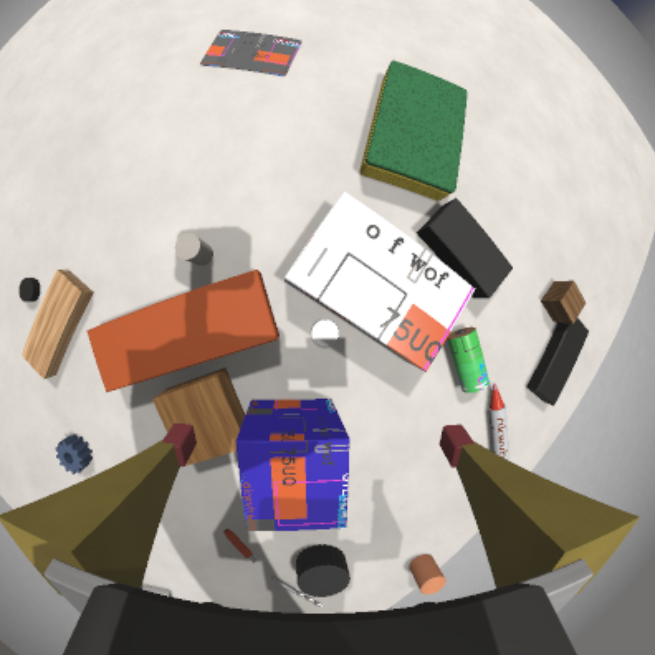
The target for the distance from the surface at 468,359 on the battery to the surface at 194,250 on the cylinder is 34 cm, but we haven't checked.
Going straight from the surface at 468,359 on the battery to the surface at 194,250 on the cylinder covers 22 cm.
